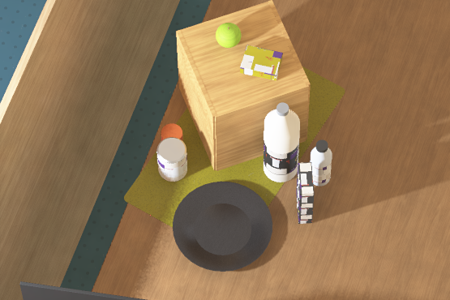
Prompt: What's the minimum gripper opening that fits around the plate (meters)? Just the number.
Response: 0.25

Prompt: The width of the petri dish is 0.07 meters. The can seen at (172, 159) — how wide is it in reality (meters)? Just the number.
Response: 0.07

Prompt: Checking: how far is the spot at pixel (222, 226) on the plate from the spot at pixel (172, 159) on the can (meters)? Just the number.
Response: 0.21

